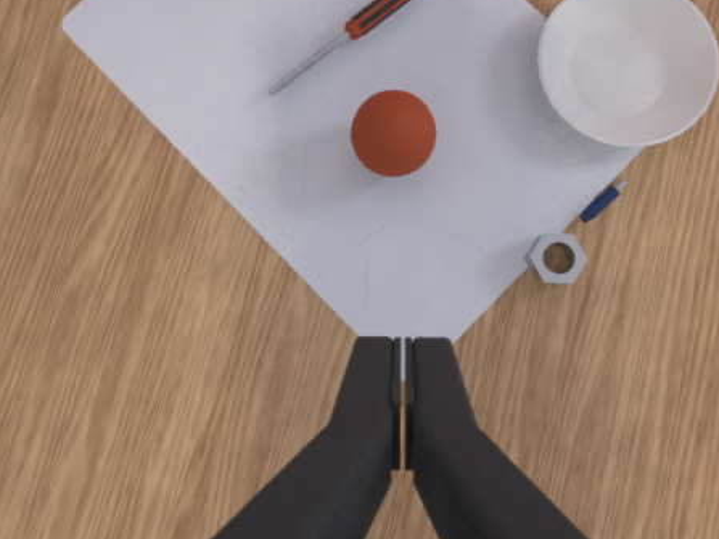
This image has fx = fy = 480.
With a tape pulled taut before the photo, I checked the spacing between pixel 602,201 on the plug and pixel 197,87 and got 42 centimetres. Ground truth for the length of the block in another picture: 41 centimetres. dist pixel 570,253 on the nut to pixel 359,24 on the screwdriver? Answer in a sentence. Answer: It comes to 30.2 centimetres.
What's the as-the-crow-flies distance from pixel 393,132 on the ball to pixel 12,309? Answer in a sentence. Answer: I get 41.6 centimetres.
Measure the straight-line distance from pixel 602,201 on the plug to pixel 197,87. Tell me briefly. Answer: 42 centimetres, going by the figure you gave.
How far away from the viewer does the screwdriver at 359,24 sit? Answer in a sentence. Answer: The depth is 45.7 centimetres.
